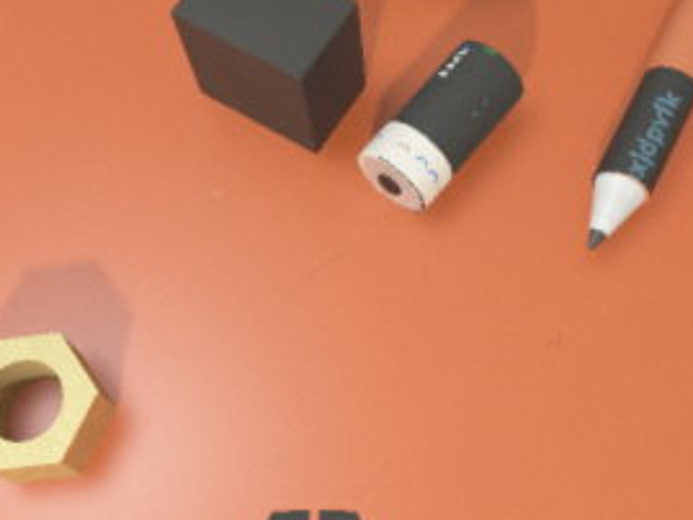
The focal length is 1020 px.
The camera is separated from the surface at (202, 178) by 333 mm.
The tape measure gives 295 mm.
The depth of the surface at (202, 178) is 295 mm.
